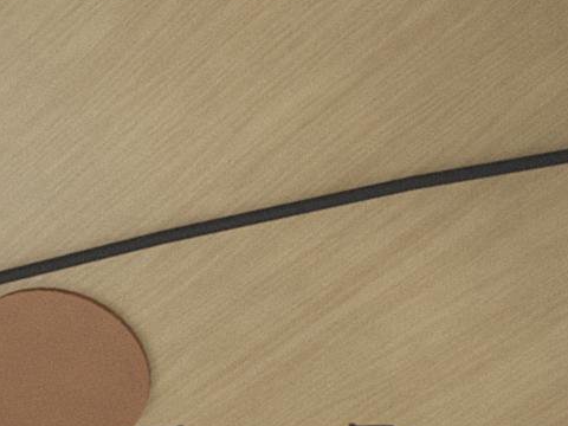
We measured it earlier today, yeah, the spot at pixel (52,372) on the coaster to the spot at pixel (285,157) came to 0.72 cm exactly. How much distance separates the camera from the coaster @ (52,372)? about 27.8 cm
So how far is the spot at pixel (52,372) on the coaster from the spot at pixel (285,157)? I think there's been a mix-up: it looks like 15.7 cm, not 0.72 cm.
